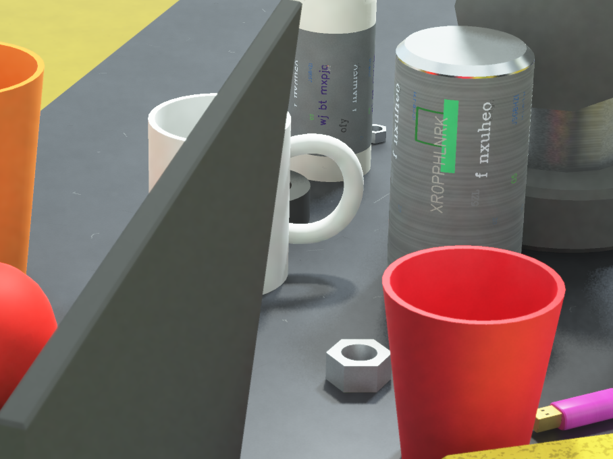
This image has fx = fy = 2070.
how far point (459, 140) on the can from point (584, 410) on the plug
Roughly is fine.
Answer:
15 centimetres.
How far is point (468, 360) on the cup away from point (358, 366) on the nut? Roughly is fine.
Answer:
11 centimetres.
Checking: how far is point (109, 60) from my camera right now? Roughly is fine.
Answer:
132 centimetres.
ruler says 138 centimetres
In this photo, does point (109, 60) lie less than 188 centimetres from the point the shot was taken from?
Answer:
Yes.
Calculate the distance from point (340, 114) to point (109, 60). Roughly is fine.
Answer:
26 centimetres.
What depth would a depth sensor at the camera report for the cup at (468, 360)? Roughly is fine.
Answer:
85 centimetres.
